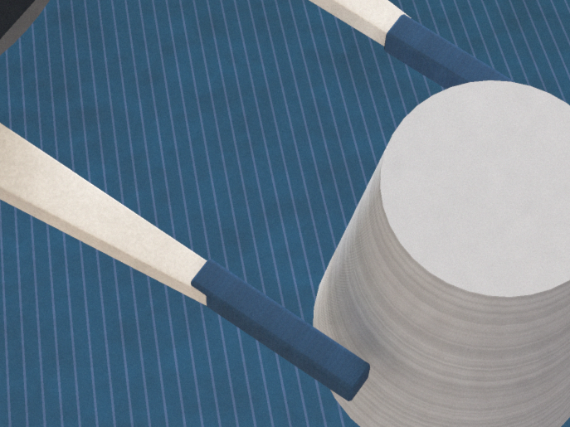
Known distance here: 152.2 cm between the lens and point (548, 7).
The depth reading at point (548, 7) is 152.2 cm.
